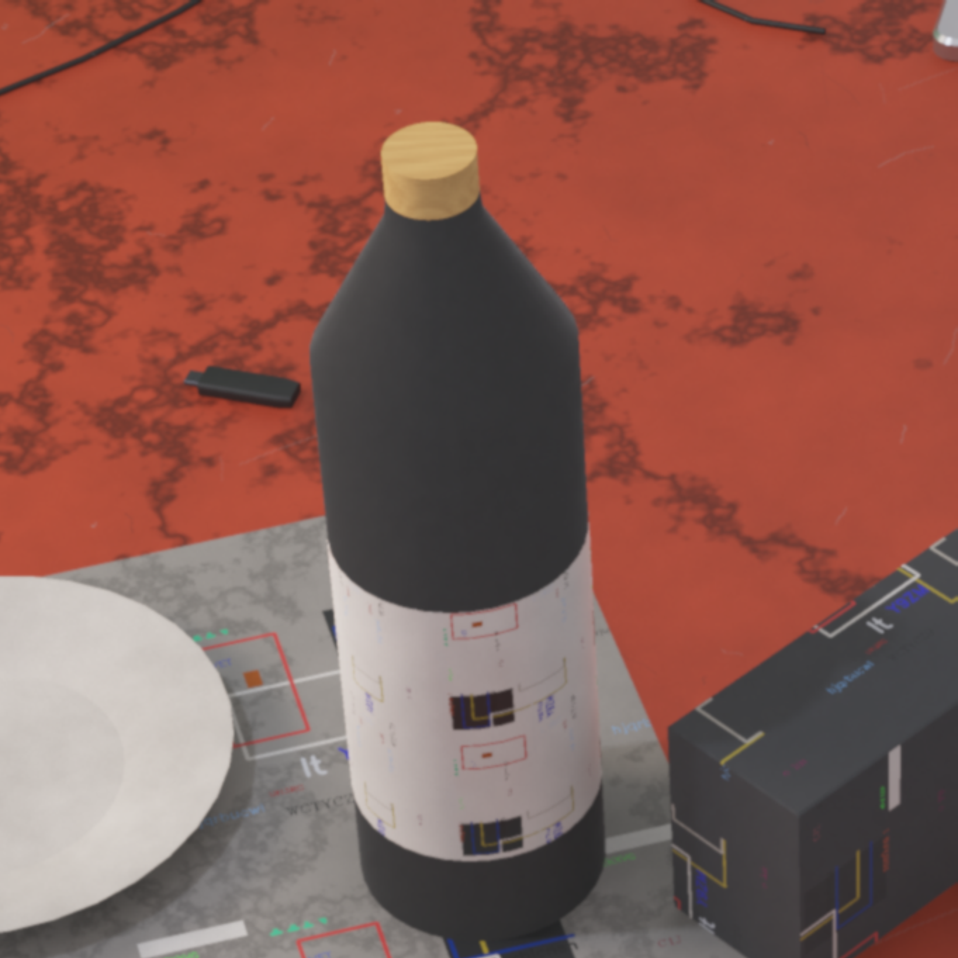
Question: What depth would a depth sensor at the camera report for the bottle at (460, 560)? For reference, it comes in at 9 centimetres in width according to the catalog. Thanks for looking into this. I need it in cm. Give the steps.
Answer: Physical span ≈ 9.0 cm (from the question)
Edge pixels: (327, 538), (589, 524)
Span in pixels = √((589 − 327)² + (538 − 524)²) = 262 px
Focal length ≈ 4650 px
Distance from the camera = focal length × physical span ÷ span in pixels = 4650 × 9.0 ÷ 262 = 159.7 cm
